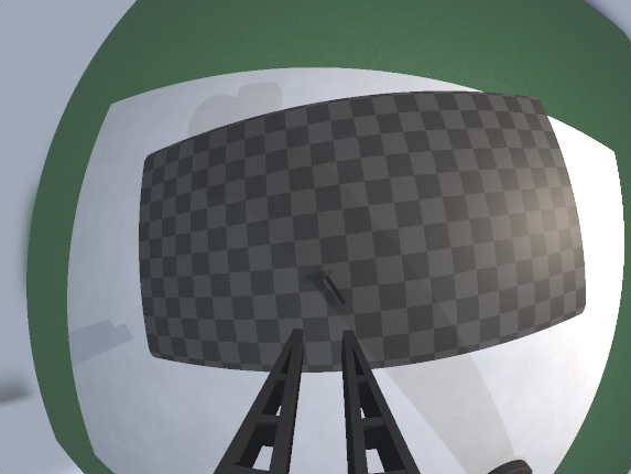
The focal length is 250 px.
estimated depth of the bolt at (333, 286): 21.3 cm
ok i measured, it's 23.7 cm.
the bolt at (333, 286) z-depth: 23.7 cm
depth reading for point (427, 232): 23.4 cm
